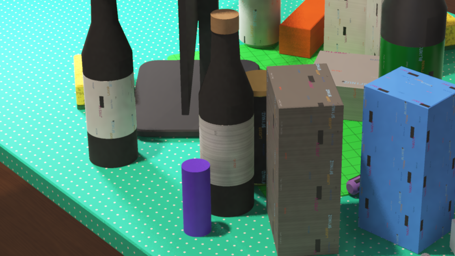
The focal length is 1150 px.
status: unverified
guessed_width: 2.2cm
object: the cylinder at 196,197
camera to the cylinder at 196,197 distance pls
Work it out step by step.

Real span: about 3.0 cm
Edge pixels: (182, 198), (210, 197)
Apparent span = sqrt((210 - 182)^2 + (198 - 197)^2) = 28 px
Depth = focal length * real span / apparent span = 1150 * 3.0 / 28 = 123.2 cm
